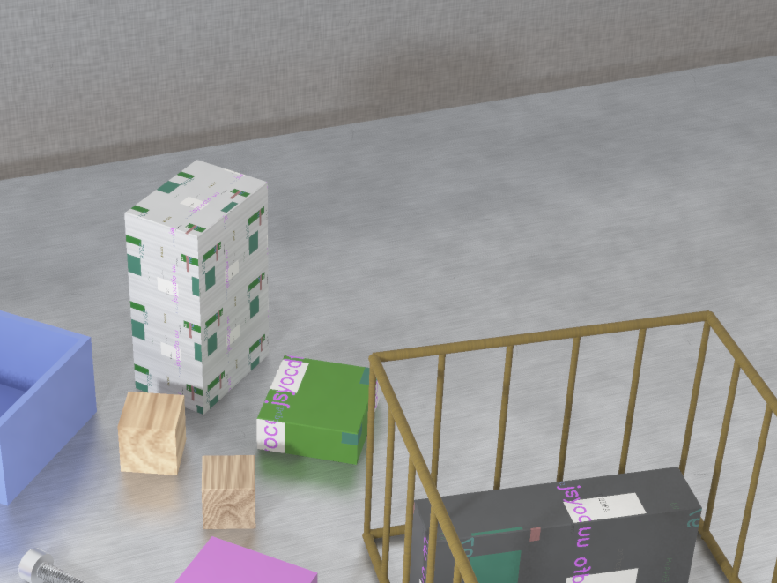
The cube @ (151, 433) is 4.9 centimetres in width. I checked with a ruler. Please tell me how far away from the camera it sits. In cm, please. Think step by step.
True size = 4.9 cm (your figure)
Edge pixels: (118, 431), (185, 435)
Apparent size = sqrt((185 - 118)^2 + (435 - 431)^2) = 67 px
Focal length ≈ 1700 px
Depth = focal length * true size / apparent size = 1700 * 4.9 / 67 = 124.3 cm
